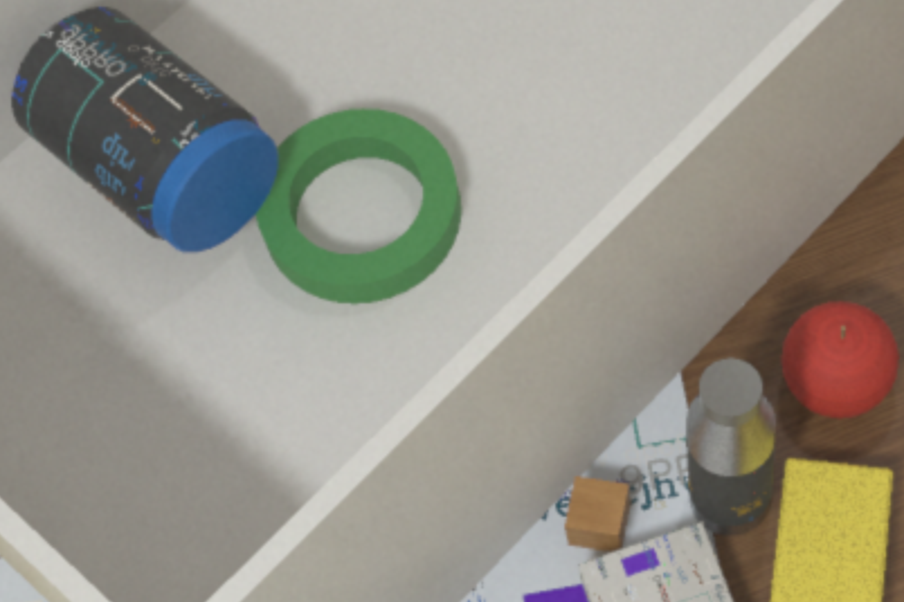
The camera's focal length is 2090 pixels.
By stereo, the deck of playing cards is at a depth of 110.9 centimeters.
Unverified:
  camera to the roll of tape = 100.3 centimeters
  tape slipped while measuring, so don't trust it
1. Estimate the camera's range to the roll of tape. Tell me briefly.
About 115.9 centimeters.
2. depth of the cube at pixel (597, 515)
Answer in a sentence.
I'd say 108.7 centimeters.
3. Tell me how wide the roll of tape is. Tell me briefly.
Roughly 11.2 centimeters.
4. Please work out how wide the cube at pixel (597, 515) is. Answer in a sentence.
I'd say 2.9 centimeters.
